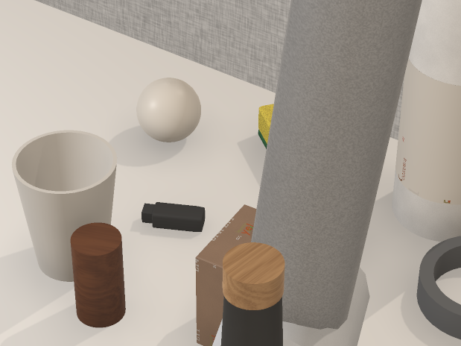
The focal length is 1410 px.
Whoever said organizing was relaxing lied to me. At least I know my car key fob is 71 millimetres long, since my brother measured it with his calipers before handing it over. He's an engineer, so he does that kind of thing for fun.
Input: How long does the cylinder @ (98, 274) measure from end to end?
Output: 80 millimetres
